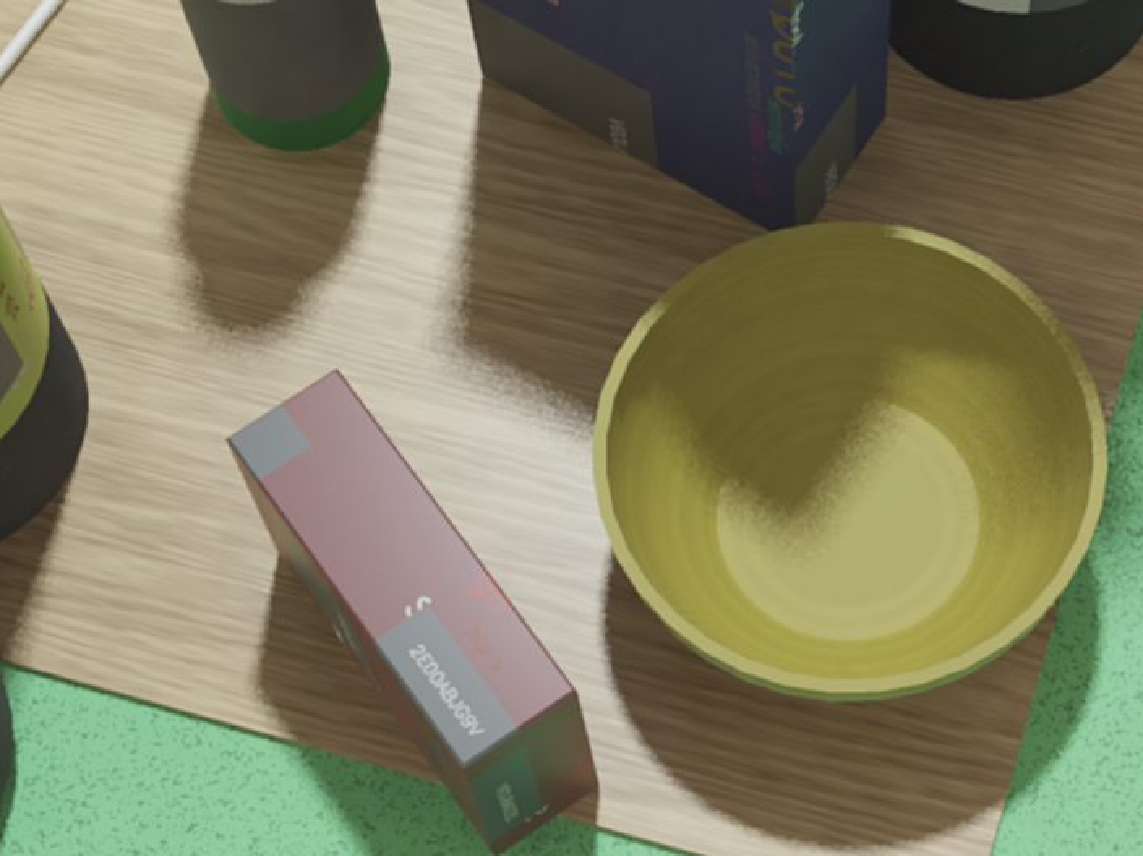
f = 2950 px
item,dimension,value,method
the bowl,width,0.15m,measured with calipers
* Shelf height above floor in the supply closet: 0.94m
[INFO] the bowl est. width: 0.15m.
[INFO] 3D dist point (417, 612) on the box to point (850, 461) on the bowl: 0.17m.
